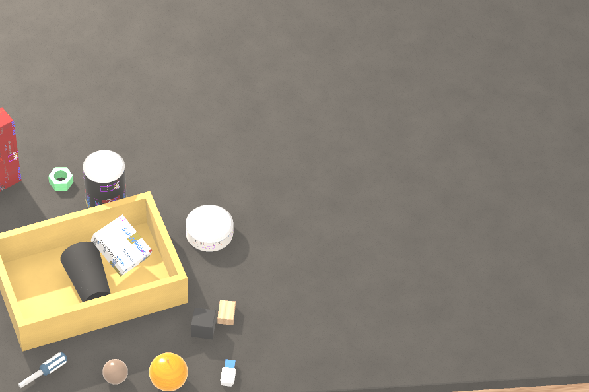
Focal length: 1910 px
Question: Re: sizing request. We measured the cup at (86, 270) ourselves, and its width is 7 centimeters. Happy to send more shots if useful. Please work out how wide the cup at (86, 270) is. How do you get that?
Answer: Real size = 7.0 cm (as stated)
So the width is 7.0 cm.
